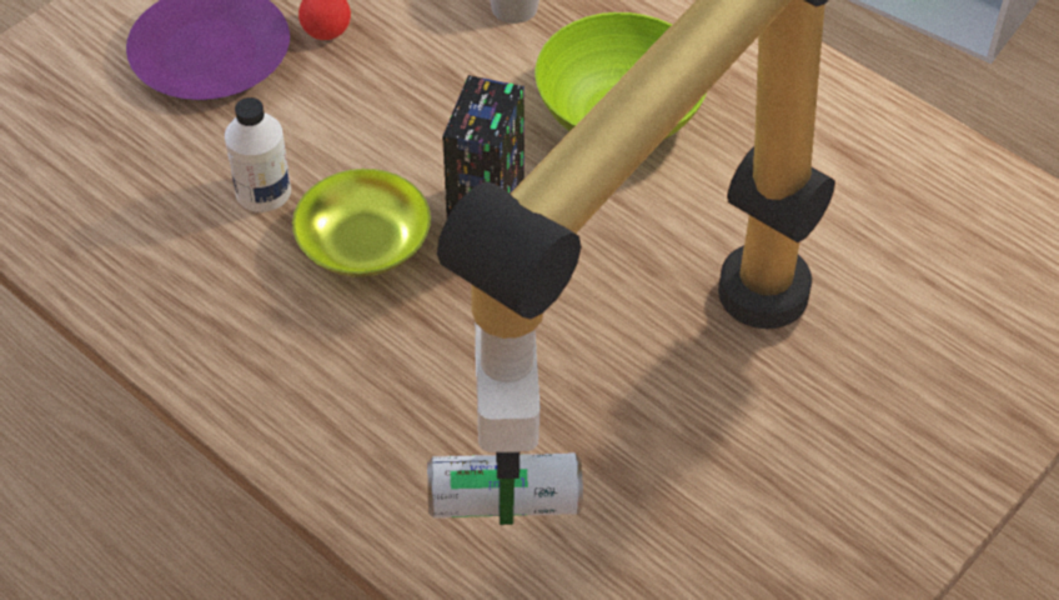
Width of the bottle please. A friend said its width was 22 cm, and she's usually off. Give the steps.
Depth ≈ 191.1 cm
Opposite edges: (228, 159), (283, 150)
Apparent size = √((283 - 228)² + (159 - 150)²) = 56 px
Focal length ≈ 1790 px
True size = depth · apparent size / focal length = 191.1 · 56 / 1790 = 6.0 cm
